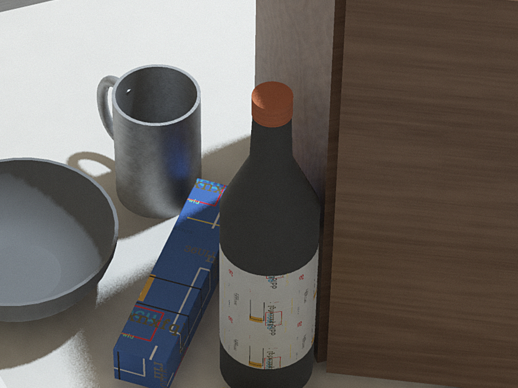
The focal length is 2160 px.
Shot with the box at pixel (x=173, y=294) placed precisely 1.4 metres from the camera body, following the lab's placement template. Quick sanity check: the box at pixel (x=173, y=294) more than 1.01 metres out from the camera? yes
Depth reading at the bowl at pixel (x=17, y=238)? 1.47 metres
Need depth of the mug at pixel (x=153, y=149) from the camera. 1.44 metres
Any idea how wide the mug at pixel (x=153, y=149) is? 0.06 metres
